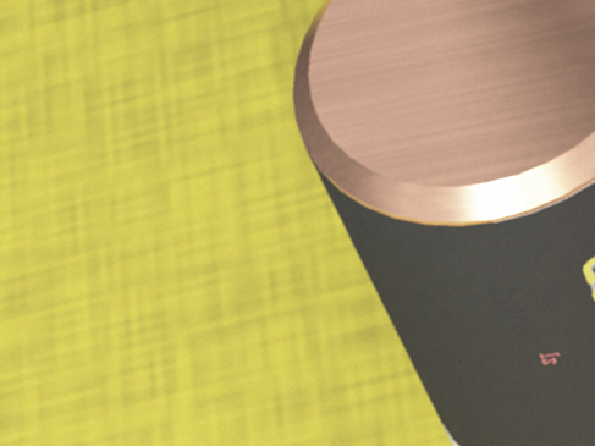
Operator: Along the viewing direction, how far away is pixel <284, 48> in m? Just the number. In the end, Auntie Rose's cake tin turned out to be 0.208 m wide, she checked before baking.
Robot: 0.618
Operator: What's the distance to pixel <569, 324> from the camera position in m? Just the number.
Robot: 0.452
